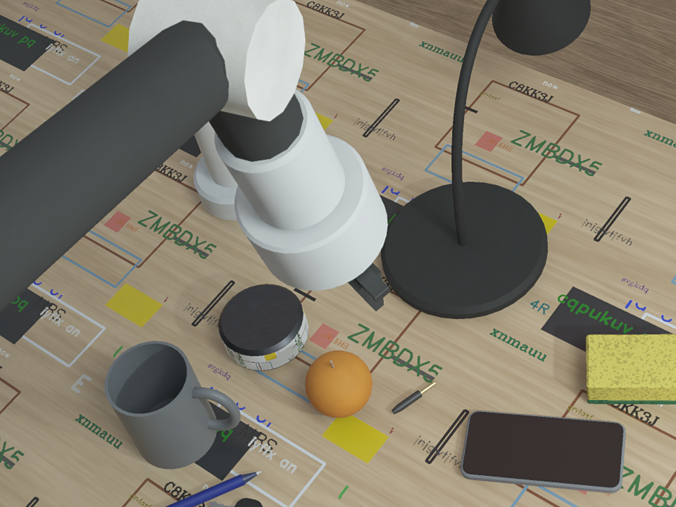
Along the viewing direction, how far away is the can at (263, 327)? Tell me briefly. Estimated at 126 centimetres.
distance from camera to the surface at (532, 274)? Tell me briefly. The camera is 126.5 centimetres from the surface at (532, 274).
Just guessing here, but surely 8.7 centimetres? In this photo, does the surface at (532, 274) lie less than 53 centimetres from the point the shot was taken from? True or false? false
